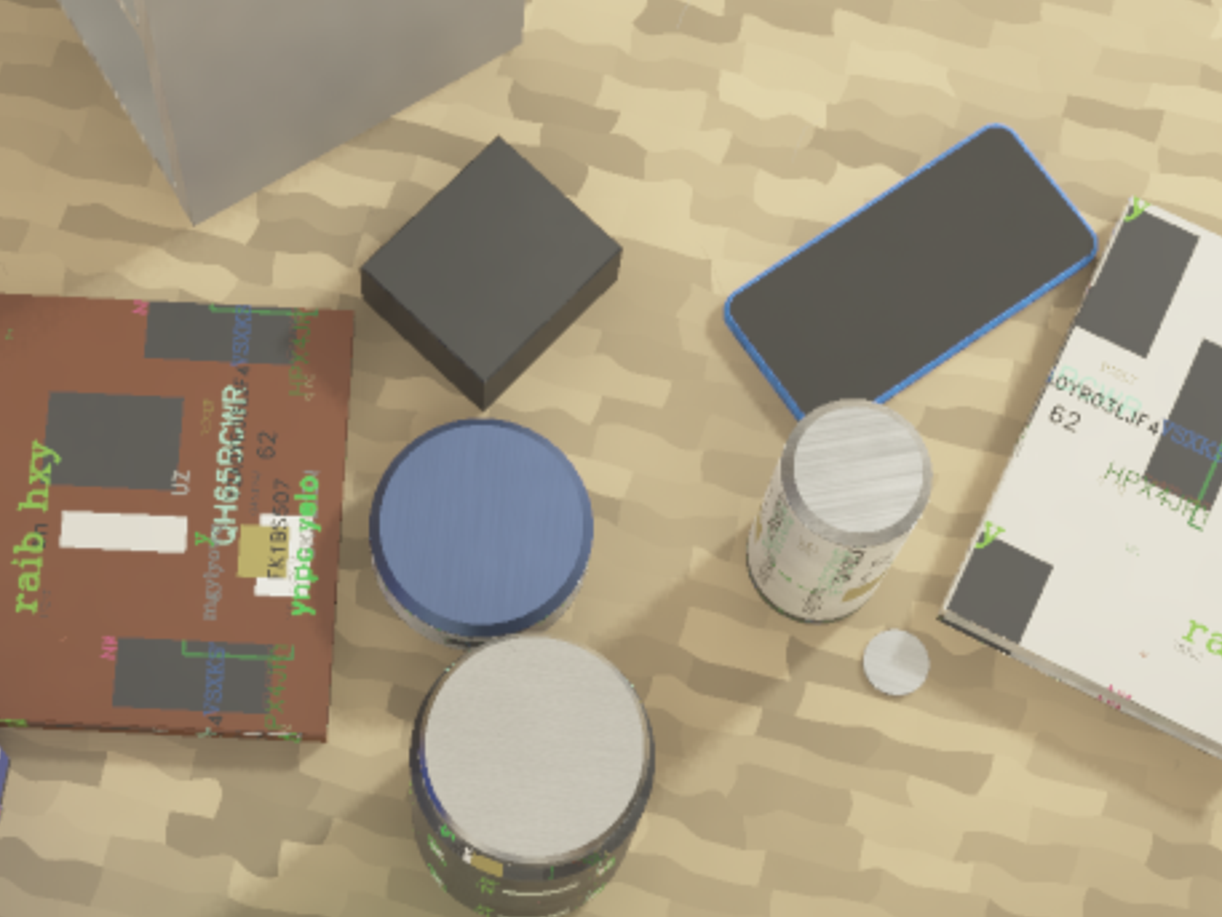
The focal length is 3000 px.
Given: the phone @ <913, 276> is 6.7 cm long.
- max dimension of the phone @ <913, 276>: 6.7 cm
